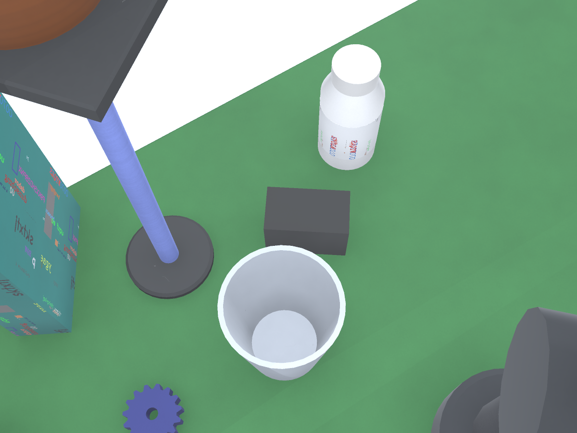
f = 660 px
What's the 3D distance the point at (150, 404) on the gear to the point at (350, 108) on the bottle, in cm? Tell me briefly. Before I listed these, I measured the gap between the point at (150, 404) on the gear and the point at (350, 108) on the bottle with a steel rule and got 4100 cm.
I think there's been a mix-up: it looks like 22 cm, not 4100 cm.
